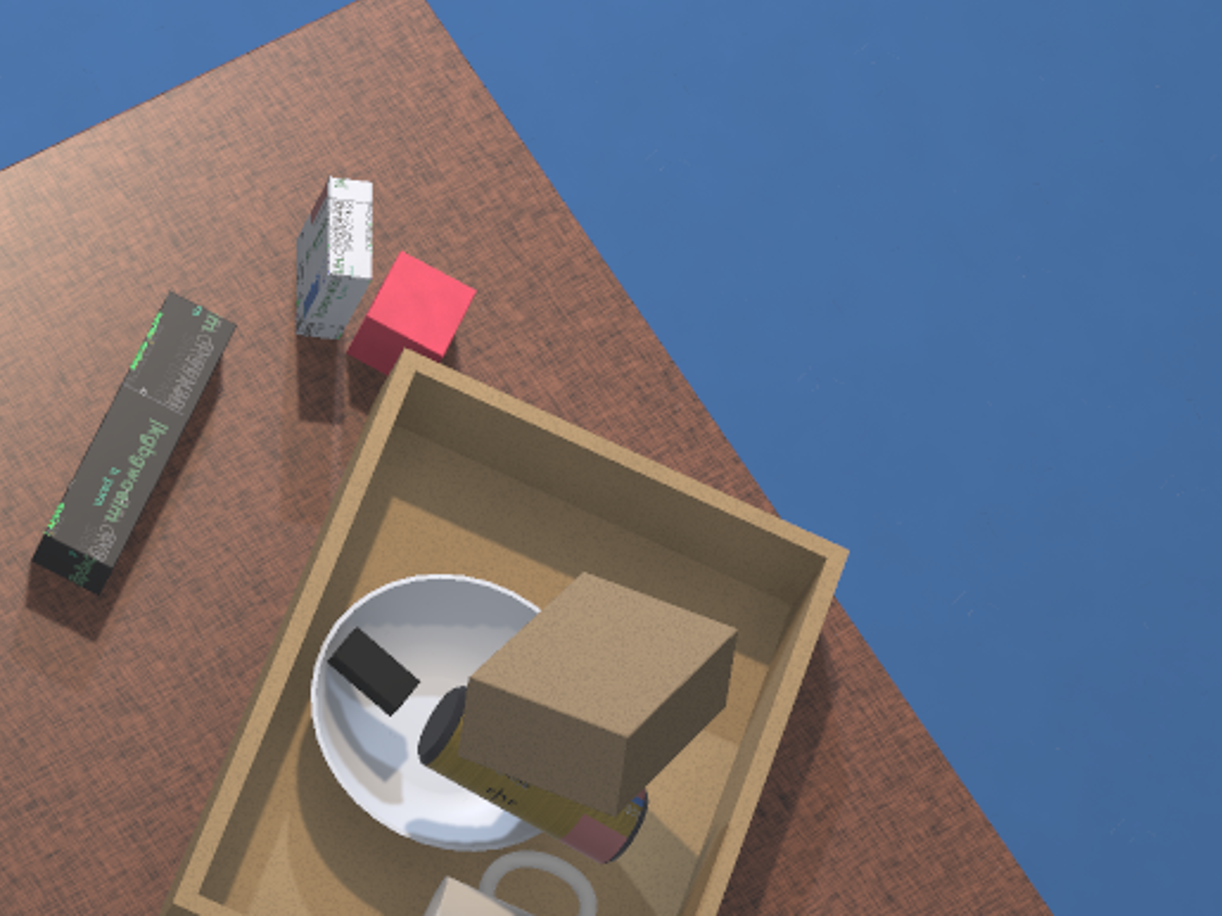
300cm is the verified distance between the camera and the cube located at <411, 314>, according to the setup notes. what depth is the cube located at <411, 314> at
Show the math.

Depth ≈ 300.0 cm (given)
There's nothing to calculate: the depth is 300.0 cm.
